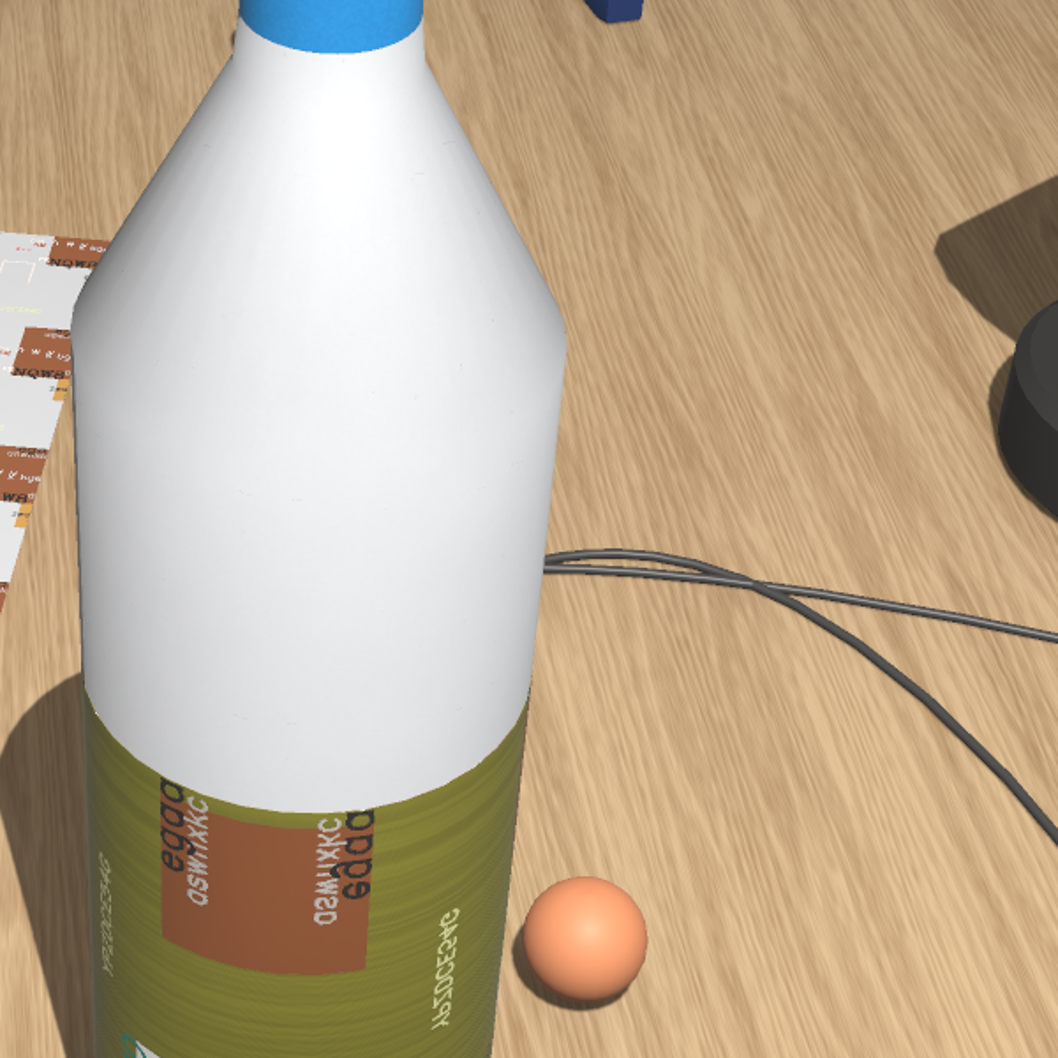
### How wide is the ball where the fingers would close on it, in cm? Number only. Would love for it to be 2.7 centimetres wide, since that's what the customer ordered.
3

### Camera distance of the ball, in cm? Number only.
64.2

